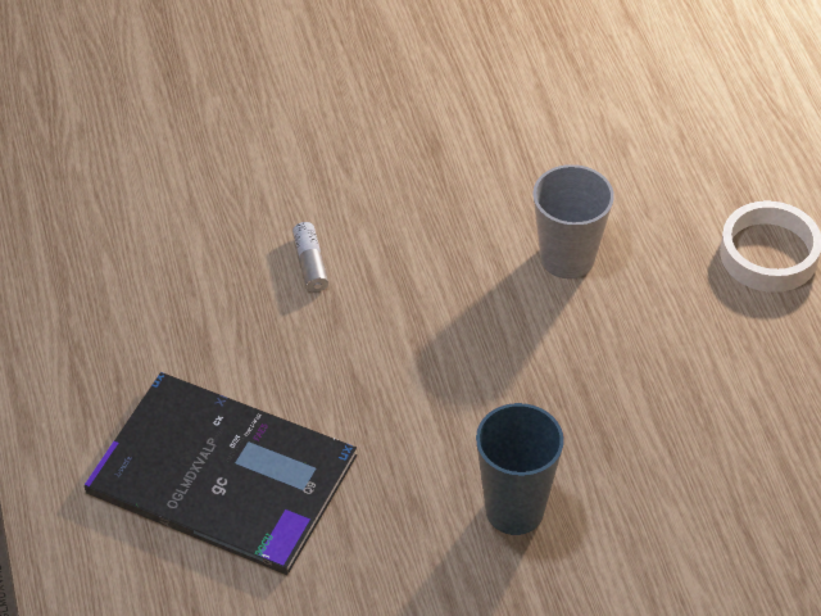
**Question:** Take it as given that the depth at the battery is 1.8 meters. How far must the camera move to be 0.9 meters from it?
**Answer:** 0.9 meters.

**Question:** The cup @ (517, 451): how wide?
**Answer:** Approx. 0.06 meters.

